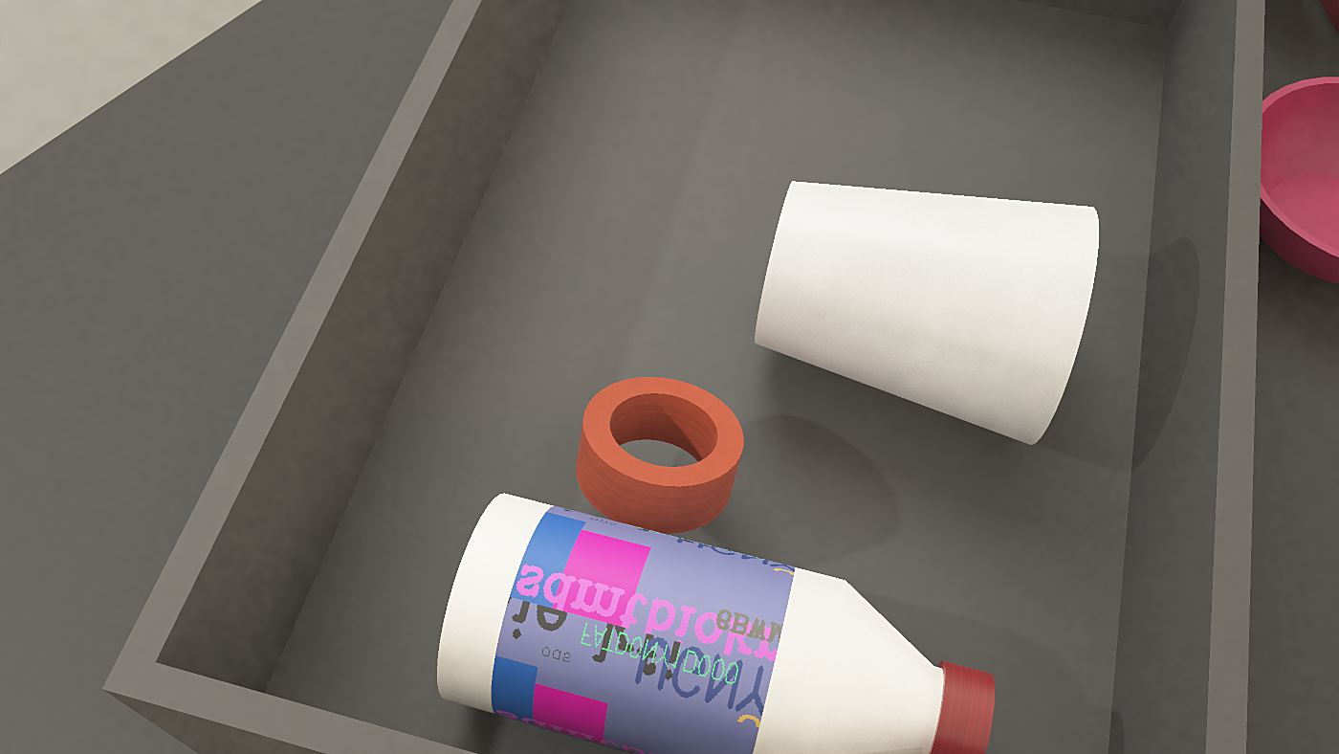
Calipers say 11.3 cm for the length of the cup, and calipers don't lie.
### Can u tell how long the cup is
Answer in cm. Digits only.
11.3

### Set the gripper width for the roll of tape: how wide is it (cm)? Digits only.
5.6

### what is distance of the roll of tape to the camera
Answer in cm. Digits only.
40.6

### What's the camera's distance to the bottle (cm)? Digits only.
36.9

